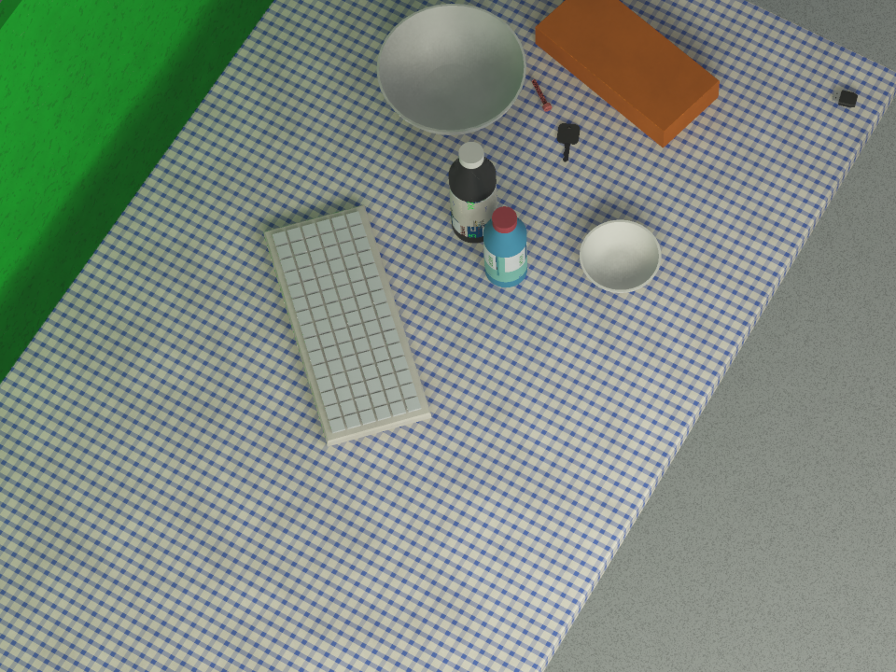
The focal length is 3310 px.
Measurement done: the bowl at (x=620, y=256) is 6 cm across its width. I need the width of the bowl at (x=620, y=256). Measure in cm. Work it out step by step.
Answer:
Physical span ≈ 6.0 cm, as given
No estimate is needed, so the answer is 6.0 cm.
